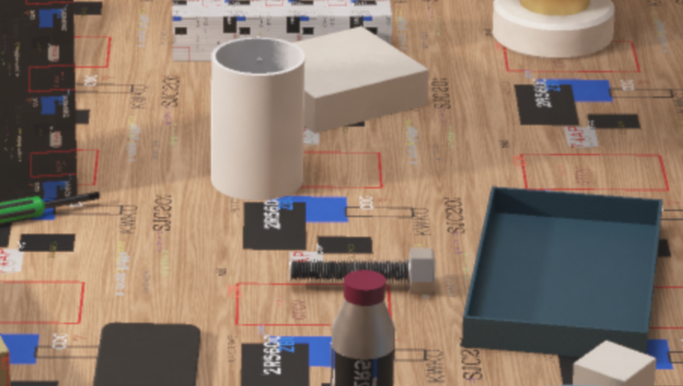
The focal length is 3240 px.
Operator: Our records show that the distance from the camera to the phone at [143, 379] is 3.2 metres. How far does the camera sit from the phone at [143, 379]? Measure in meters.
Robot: That's given as 3.2 metres.
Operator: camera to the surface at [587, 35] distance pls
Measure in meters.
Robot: 3.93 metres.
